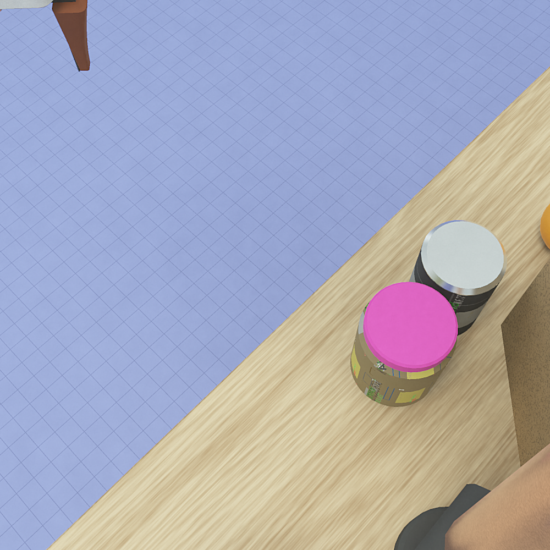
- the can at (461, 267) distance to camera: 59.3 centimetres
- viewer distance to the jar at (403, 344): 56.2 centimetres
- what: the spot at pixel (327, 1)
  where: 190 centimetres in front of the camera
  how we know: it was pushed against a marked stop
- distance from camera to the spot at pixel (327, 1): 190 centimetres
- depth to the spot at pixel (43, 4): 40.4 centimetres
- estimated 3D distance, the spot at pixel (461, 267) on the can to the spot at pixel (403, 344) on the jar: 9 centimetres
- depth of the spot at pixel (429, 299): 58.1 centimetres
